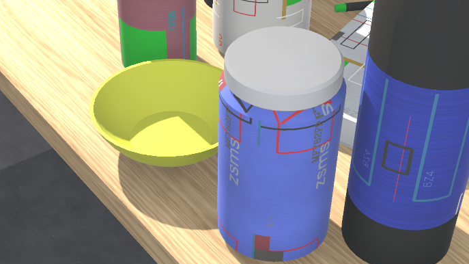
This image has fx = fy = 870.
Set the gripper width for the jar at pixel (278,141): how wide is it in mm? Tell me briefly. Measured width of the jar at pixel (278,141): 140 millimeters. 140 millimeters, going by the figure you gave.
